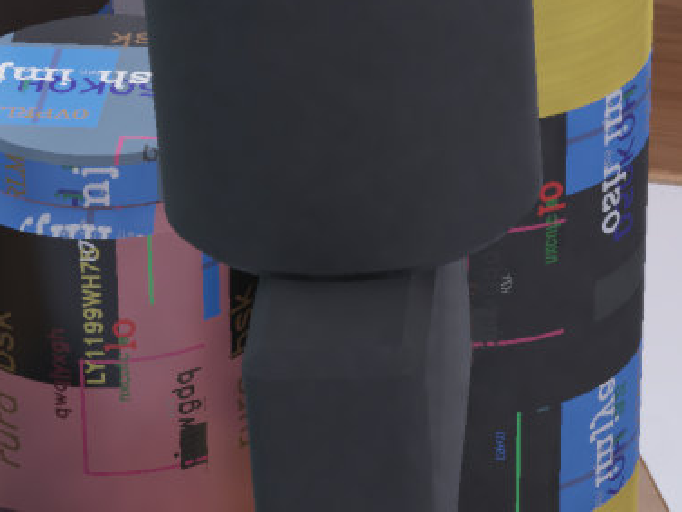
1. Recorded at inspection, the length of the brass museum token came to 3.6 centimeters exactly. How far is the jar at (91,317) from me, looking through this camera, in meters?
0.99
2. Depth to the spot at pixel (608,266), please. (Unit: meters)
0.976
